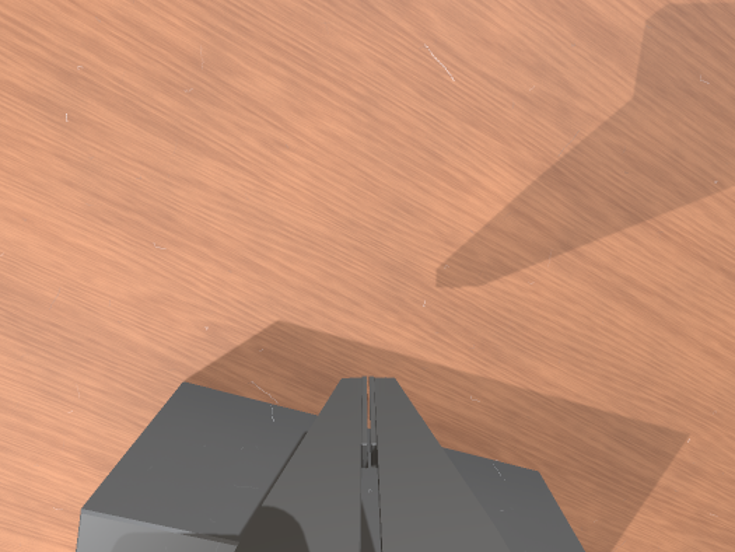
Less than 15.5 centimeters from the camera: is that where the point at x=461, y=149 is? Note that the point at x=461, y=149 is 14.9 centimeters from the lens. Yep.
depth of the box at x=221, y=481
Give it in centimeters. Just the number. 13.1
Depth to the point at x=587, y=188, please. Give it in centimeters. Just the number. 15.4
